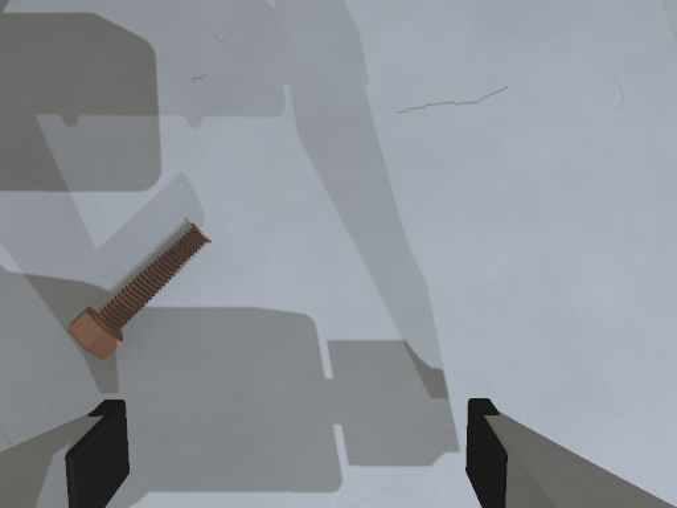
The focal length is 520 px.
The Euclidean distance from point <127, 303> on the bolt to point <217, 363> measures 2.9 cm.
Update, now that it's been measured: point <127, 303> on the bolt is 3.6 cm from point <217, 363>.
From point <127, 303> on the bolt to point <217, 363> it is 3.6 cm.
